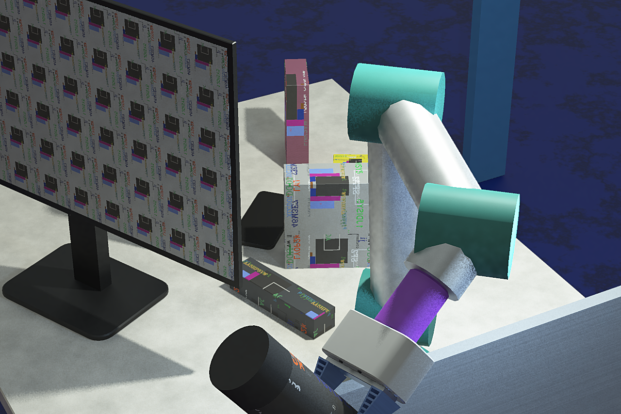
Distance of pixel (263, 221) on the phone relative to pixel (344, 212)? 0.7ft
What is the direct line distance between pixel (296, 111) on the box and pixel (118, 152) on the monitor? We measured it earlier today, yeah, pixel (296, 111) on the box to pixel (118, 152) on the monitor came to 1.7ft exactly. 1.7ft
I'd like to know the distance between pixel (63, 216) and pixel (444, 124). 7.1ft
